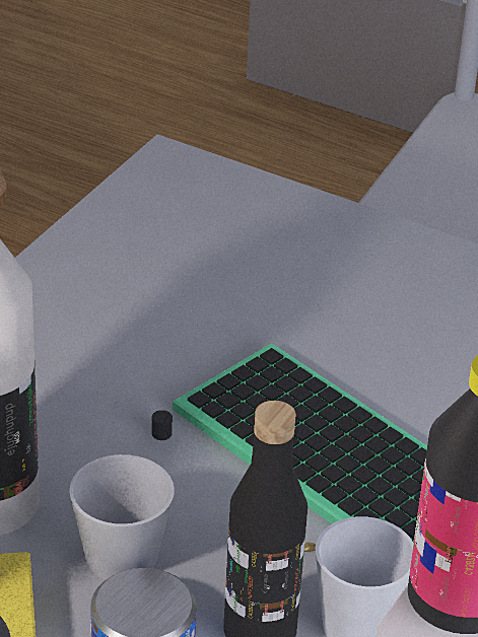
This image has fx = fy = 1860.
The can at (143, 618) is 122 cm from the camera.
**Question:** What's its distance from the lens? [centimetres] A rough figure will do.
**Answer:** 122

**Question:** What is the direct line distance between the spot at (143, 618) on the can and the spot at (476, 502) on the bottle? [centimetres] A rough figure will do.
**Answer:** 39

